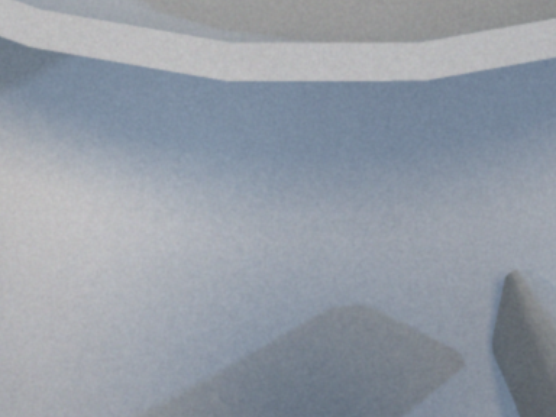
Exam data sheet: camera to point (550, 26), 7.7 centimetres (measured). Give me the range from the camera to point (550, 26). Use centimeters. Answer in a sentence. The camera depth at point (550, 26) is 7.7 centimetres.
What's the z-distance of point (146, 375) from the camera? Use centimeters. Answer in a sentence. In camera coordinates, point (146, 375) has a depth of 13.2 centimetres.
